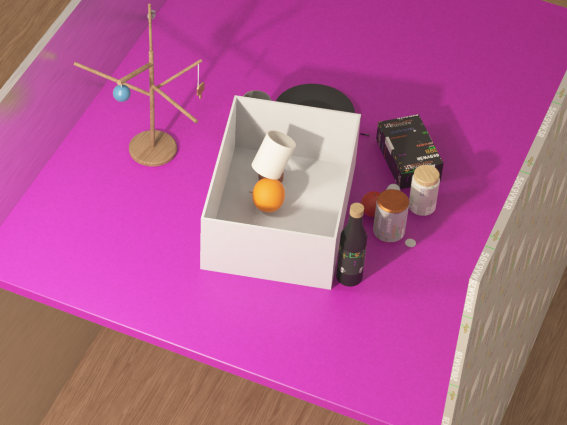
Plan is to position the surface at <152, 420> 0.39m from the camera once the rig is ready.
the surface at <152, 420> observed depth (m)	4.65
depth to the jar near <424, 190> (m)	3.94
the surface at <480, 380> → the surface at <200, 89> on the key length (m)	0.95
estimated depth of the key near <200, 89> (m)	4.03
